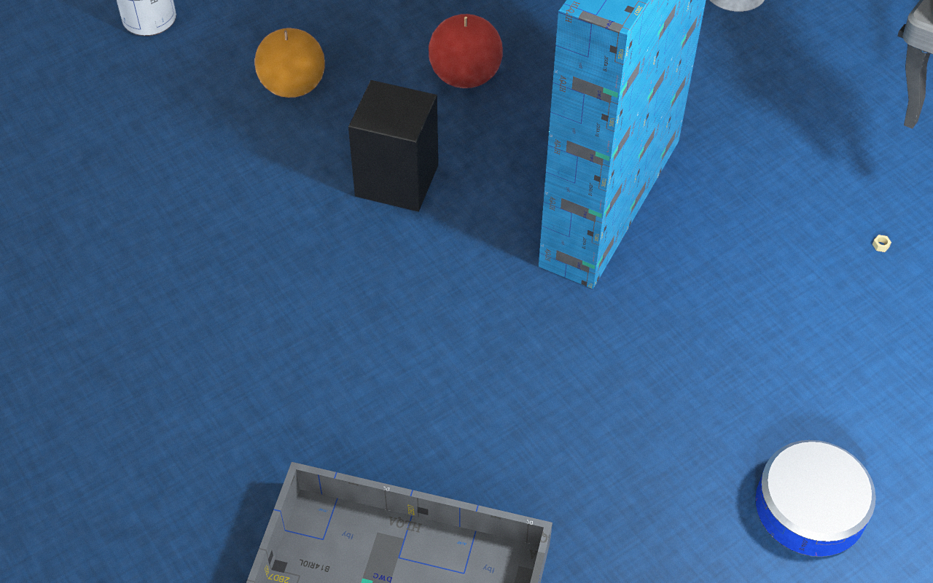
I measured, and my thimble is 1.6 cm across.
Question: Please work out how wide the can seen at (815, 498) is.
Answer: 8.3 cm

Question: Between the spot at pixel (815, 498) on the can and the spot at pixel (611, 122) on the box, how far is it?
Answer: 31.8 cm

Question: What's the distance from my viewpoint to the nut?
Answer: 120.7 cm

